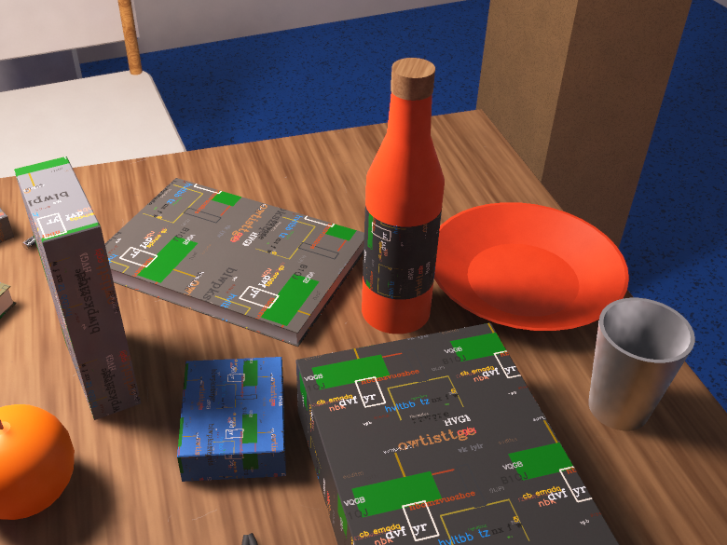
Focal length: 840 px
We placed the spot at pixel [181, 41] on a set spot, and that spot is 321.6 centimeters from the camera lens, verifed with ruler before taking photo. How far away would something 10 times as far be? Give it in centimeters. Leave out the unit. 3216
